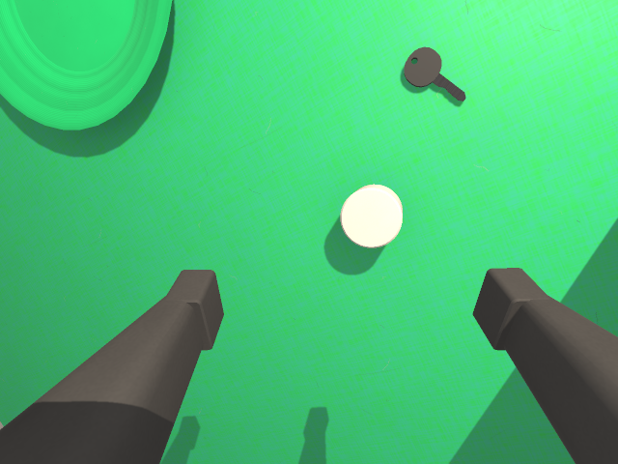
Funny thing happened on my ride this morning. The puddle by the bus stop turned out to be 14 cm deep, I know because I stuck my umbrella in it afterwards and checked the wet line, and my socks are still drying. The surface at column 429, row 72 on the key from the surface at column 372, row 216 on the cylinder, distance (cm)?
10 cm
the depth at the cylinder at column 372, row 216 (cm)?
21 cm
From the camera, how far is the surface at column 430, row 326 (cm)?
24 cm
